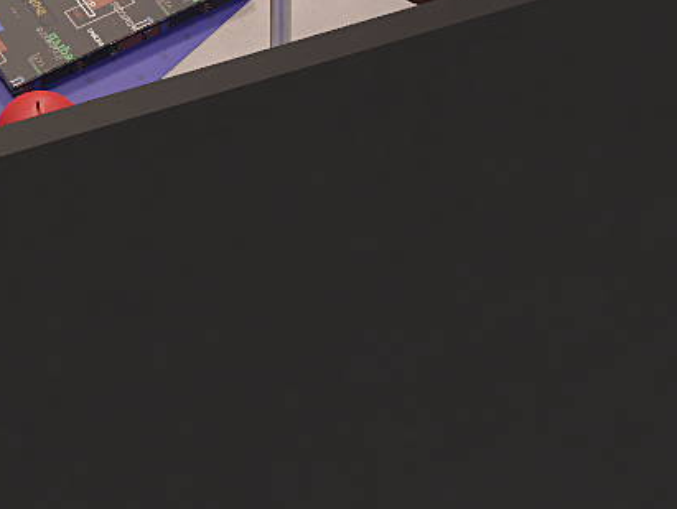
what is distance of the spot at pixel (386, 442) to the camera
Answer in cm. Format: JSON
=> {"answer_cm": 186}
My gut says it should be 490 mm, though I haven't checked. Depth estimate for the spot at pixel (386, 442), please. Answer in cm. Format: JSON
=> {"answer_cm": 186}
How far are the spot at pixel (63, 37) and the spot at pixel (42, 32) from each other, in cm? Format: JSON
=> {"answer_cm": 2}
